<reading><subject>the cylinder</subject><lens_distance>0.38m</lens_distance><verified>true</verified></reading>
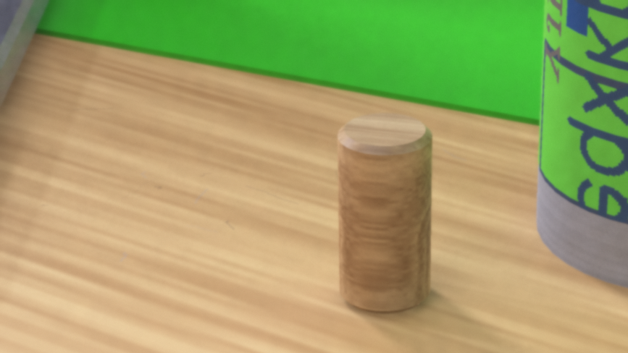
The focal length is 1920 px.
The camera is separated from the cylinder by 0.38m.
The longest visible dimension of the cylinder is 0.04m.
